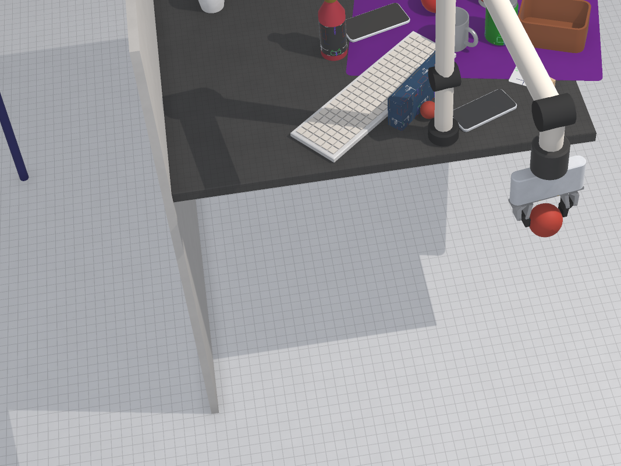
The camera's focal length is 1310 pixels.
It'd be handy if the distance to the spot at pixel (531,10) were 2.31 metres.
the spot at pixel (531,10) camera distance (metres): 3.13
